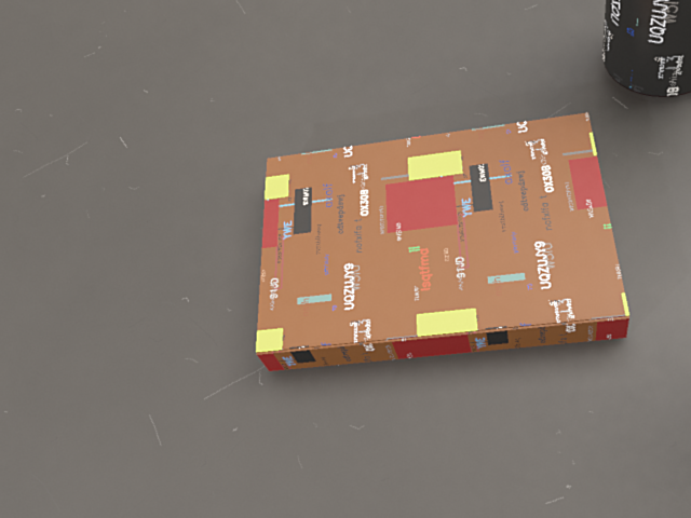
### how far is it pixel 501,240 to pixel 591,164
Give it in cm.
About 6.3cm.

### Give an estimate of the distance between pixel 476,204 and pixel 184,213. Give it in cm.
About 17.7cm.

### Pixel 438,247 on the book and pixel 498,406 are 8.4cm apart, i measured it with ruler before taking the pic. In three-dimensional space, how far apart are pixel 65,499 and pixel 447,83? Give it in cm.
About 31.7cm.

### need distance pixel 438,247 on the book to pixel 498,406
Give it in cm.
8.4cm.

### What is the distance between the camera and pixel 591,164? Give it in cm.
About 42.5cm.

